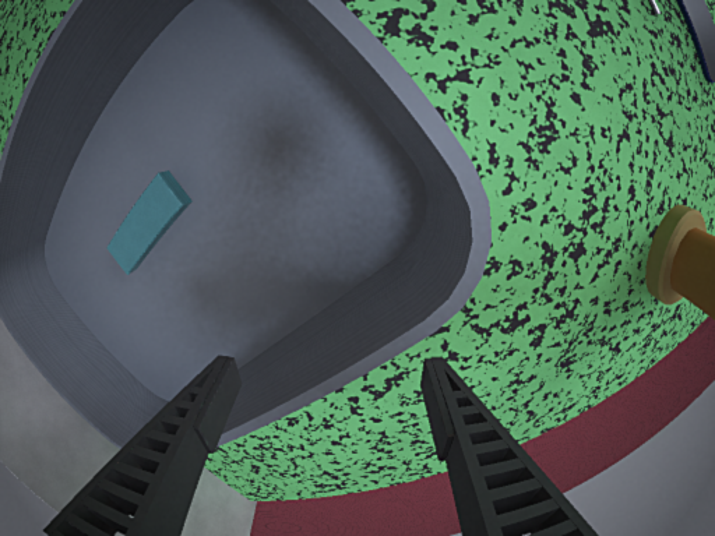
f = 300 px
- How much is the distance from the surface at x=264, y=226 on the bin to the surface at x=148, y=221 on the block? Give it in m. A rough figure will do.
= 0.07
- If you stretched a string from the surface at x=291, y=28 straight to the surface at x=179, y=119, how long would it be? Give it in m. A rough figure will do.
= 0.08
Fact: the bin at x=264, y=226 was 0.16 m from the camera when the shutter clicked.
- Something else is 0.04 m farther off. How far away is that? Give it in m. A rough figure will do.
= 0.2
